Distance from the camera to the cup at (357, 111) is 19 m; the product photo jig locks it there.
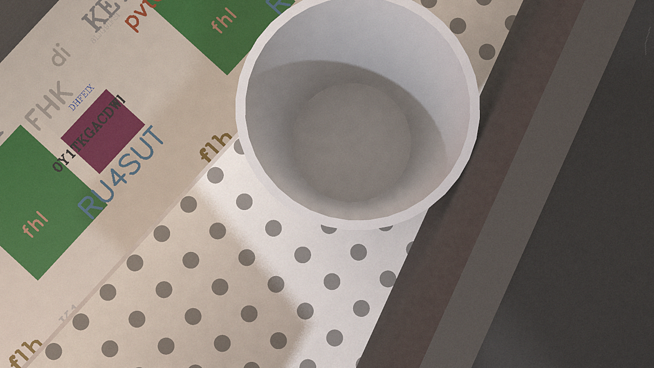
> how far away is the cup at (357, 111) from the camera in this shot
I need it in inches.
Roughly 18.6 in. The 19 m figure must have the wrong number or unit.
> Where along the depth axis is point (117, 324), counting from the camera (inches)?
Around 18.5 in.
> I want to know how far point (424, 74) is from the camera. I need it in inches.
Around 16.4 in.
